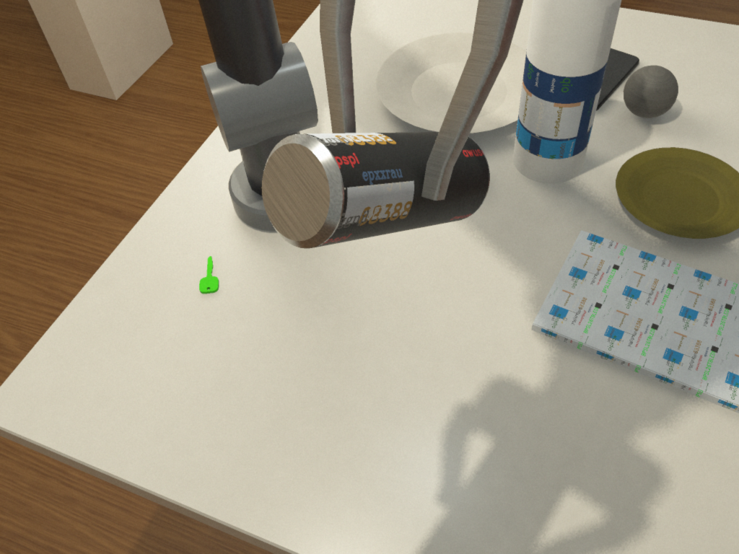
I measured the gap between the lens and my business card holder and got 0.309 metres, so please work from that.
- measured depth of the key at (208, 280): 0.796 metres
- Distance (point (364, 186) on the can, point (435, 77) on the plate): 0.739 metres
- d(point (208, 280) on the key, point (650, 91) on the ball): 0.592 metres
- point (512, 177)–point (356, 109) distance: 0.249 metres
